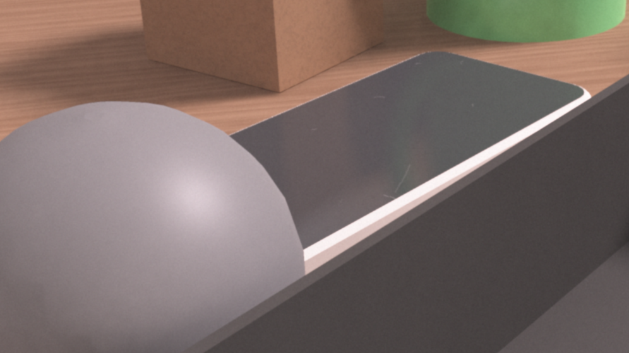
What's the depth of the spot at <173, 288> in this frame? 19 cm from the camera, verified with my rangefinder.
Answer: 19 cm.
